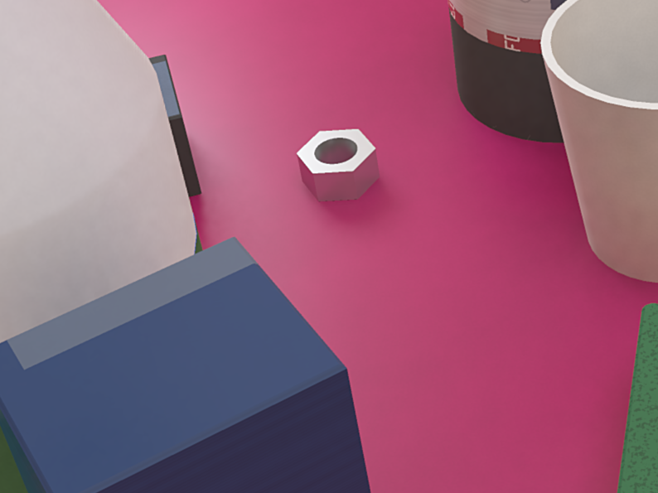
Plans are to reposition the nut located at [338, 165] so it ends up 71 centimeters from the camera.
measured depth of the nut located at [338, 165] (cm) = 56
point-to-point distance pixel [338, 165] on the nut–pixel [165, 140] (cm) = 26
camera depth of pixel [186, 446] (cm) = 22
